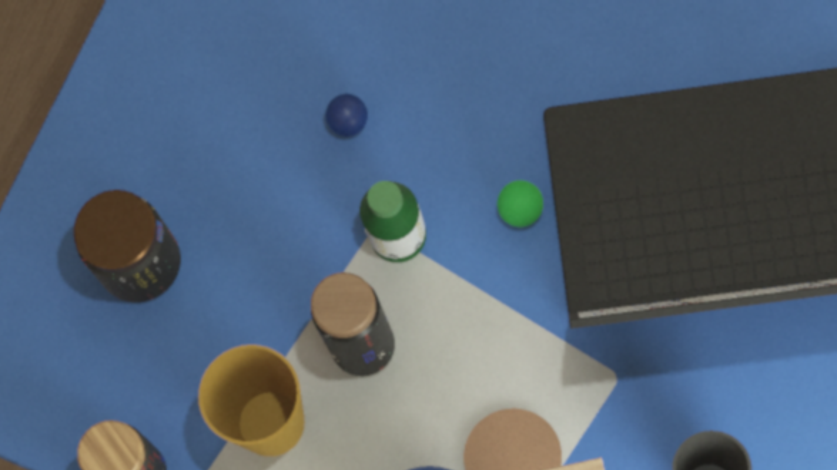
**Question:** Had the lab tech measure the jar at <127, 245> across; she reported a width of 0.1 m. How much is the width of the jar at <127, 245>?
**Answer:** 0.1 m

